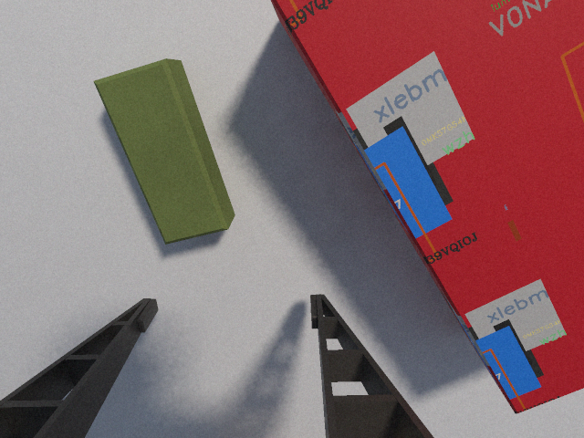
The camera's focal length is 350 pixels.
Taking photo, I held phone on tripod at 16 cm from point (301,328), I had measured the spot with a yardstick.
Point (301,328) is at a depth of 16 cm.
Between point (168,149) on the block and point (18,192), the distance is 7.3 cm.
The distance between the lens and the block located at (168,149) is 11.4 cm.
